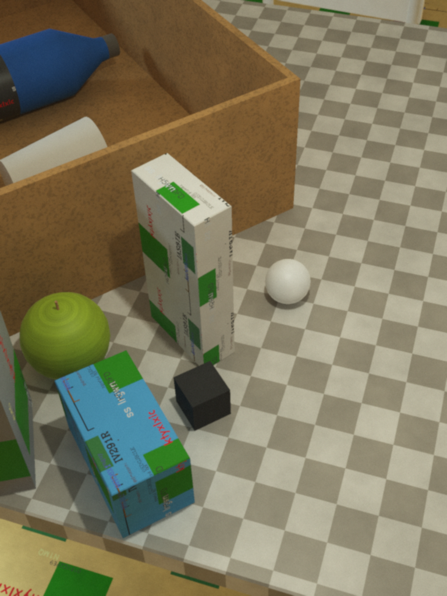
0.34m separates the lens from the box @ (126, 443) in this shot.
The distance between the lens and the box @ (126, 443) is 0.34m.
